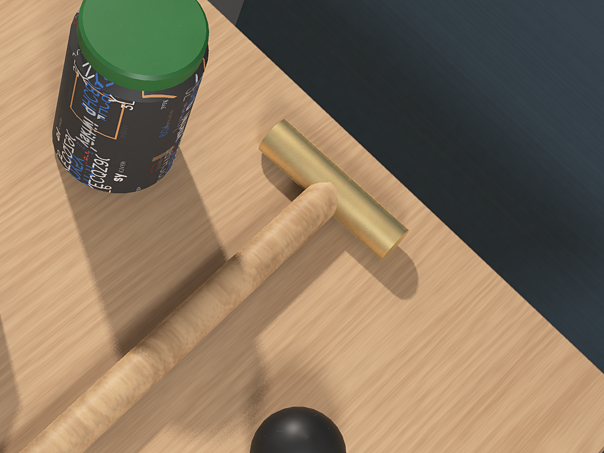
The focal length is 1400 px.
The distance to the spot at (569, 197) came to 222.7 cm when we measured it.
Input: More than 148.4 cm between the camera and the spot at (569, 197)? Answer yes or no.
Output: yes
